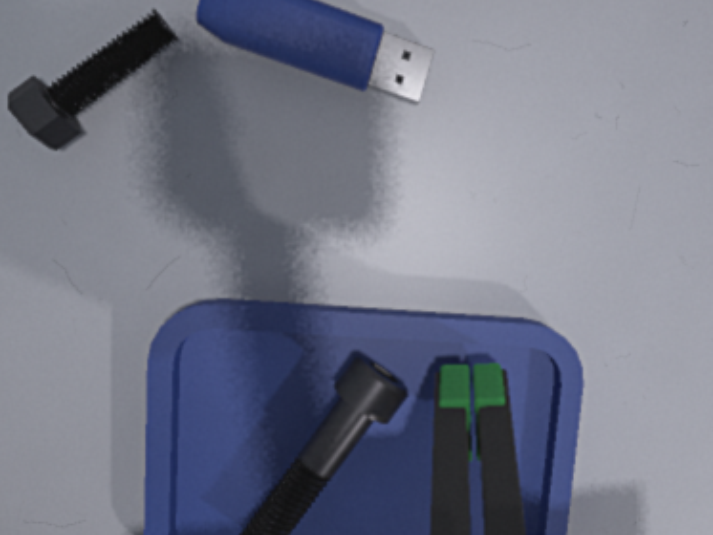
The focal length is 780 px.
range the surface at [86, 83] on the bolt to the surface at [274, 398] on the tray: 0.078 metres
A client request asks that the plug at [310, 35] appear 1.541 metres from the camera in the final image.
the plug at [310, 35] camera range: 0.173 metres
